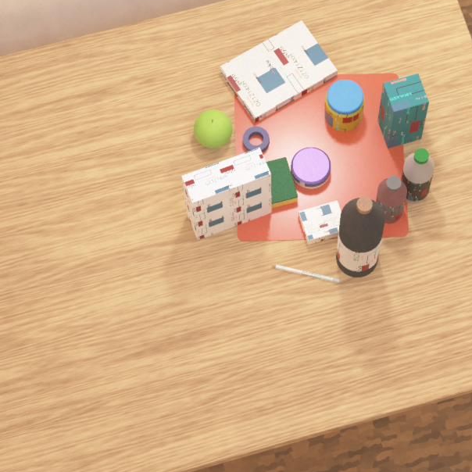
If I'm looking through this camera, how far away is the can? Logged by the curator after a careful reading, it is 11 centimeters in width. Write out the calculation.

Physical size ≈ 11.0 cm (your figure)
Edge pixels: (291, 168), (330, 168)
Size in pixels = 330 − 291 = 39 px
Focal length ≈ 1580 px
Depth = focal length × physical size ÷ size in pixels = 1580 × 11.0 ÷ 39 = 445.6 cm
